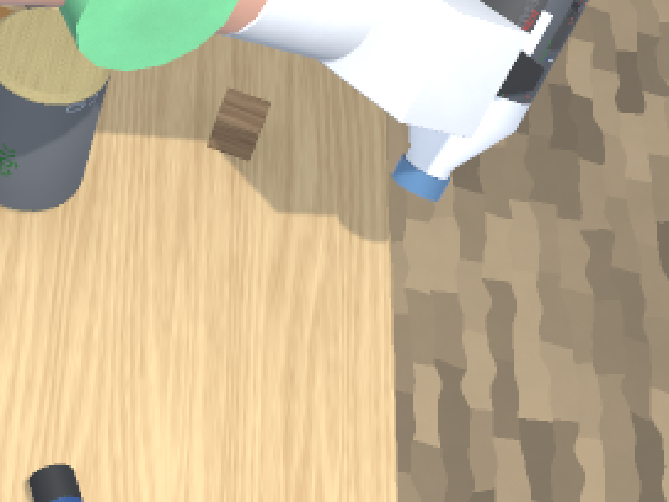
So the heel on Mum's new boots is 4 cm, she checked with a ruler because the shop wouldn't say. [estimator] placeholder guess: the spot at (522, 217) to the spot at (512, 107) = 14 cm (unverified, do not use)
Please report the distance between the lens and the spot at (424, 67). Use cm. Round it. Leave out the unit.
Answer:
104
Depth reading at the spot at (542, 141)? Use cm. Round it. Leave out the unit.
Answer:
244
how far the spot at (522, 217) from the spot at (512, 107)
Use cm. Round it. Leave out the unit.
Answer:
120
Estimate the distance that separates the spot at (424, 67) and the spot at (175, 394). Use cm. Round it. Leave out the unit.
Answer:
29
